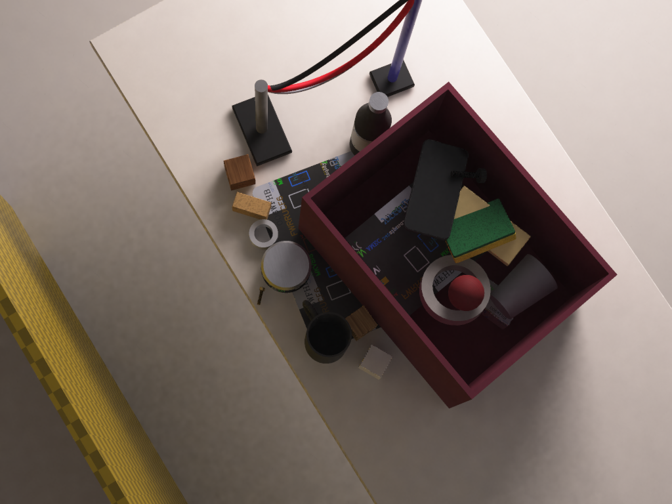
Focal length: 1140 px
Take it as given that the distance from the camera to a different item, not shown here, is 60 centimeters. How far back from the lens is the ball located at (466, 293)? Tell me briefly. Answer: The depth is 177 centimeters.
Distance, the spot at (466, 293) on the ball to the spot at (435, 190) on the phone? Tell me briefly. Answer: About 18 centimeters, straight-line.
